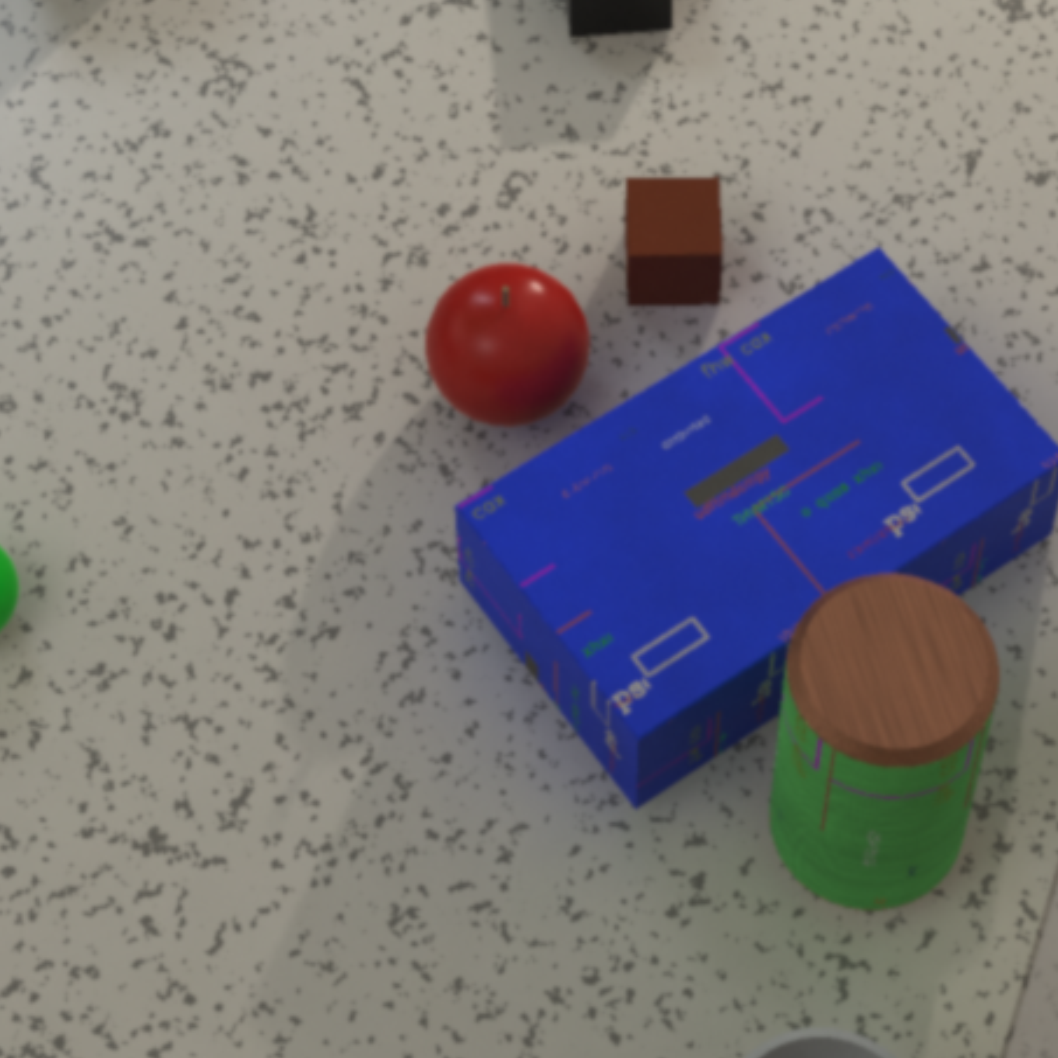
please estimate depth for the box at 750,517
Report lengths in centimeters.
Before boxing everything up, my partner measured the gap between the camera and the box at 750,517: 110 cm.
110 cm
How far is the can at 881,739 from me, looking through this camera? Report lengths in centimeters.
Approximately 98.5 cm
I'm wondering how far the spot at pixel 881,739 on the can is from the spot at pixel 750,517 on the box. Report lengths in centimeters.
Approximately 13.3 cm
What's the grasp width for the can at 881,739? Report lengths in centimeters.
Approximately 6.2 cm
